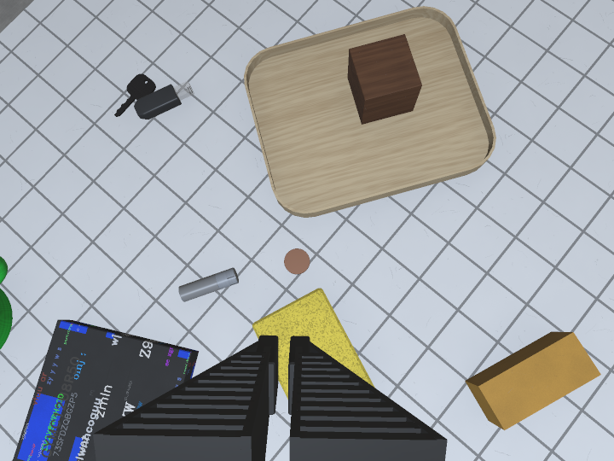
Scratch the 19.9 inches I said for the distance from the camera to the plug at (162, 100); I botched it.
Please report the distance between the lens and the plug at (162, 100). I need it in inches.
I'd estimate 17.5 inches.

